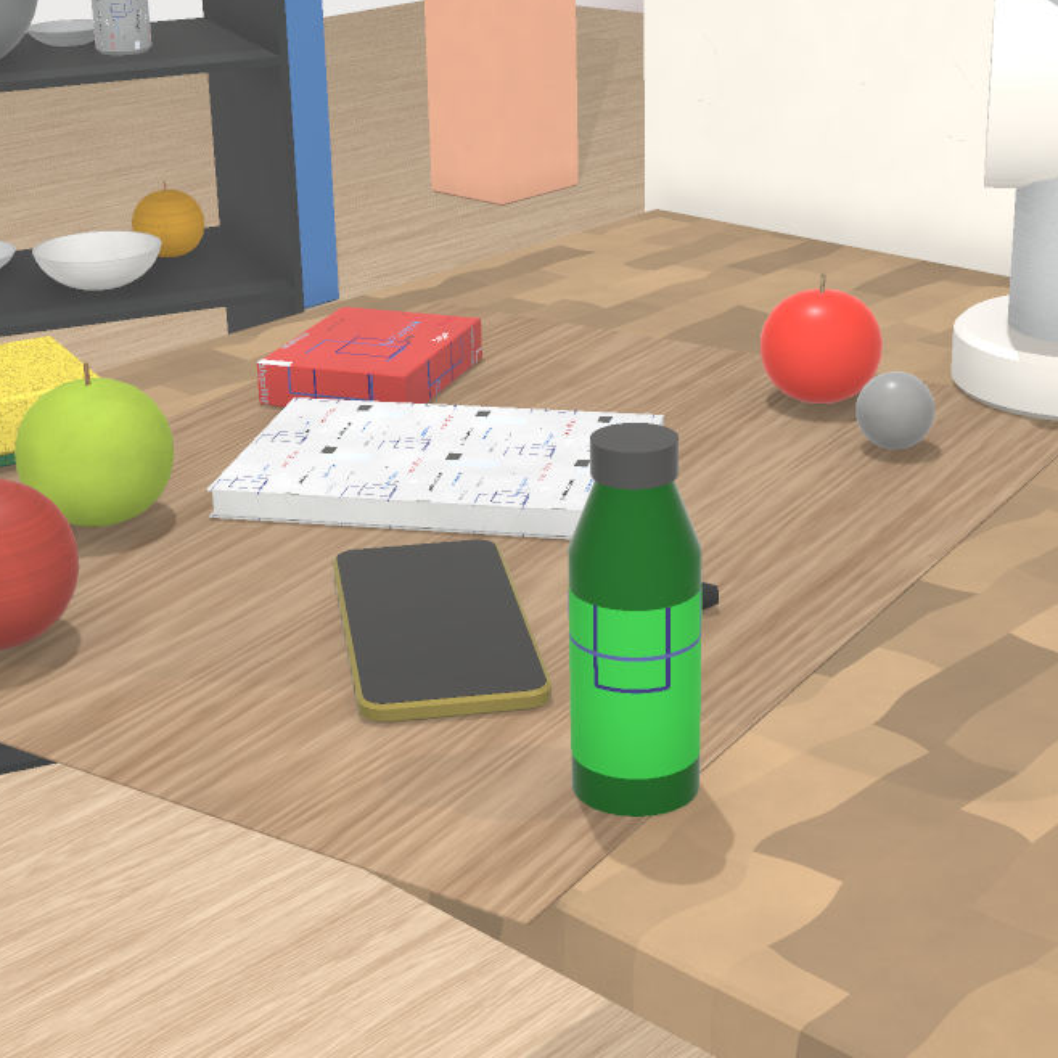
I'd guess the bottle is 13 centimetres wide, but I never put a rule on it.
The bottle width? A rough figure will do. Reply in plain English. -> 4 centimetres wide.
